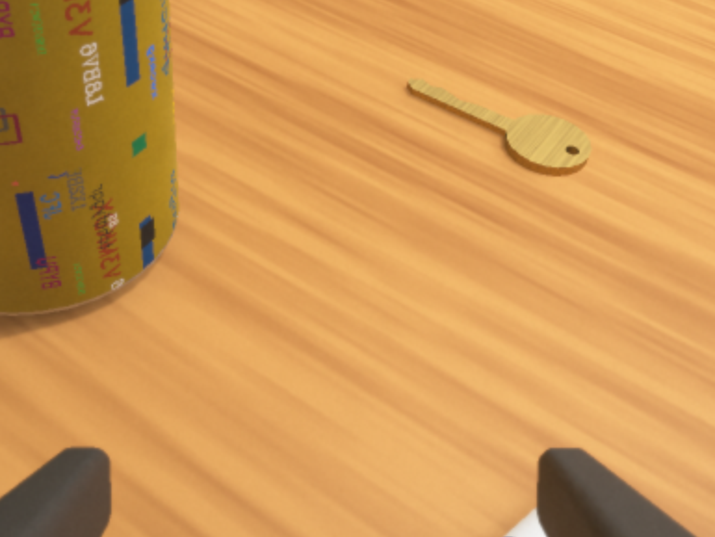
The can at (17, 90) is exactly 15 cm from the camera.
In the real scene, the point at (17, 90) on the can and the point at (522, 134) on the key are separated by 14.9 cm, point to point.
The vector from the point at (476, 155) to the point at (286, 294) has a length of 7.7 cm.
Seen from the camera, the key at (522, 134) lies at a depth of 25.5 cm.
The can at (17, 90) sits 15 cm from the camera.
